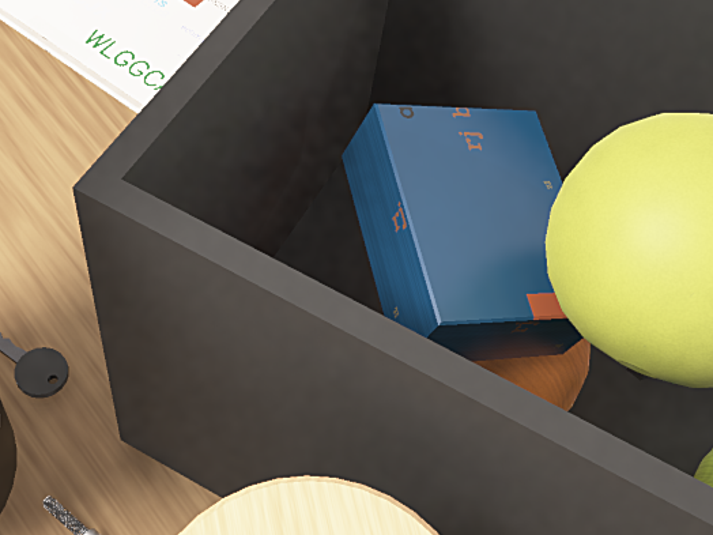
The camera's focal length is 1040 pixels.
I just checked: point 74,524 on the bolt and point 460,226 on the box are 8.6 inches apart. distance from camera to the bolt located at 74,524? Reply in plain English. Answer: The bolt located at 74,524 has a depth from the camera of 18.1 inches.
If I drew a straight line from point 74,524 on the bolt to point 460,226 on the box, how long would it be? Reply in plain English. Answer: Measured in 3D, the distance from point 74,524 on the bolt to point 460,226 on the box is 8.6 inches.
